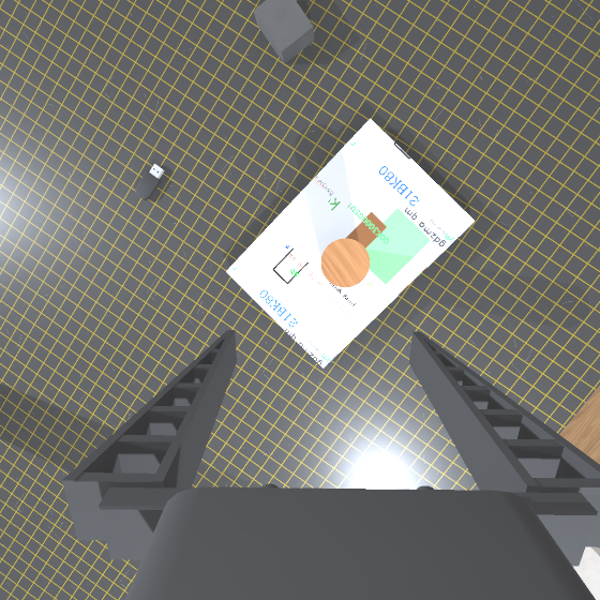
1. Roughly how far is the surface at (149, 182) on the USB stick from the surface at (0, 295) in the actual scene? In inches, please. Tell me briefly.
My estimate is 9.3 in.
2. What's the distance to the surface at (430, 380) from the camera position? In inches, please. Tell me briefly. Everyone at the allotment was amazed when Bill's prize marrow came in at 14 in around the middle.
Estimated at 5.8 in.
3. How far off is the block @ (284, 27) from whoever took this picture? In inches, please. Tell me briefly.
The depth is 14.4 in.
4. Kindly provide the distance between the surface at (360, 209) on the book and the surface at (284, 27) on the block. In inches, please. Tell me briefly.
That's roughly 7.9 in.
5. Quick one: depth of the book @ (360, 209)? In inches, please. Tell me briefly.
About 14.8 in.
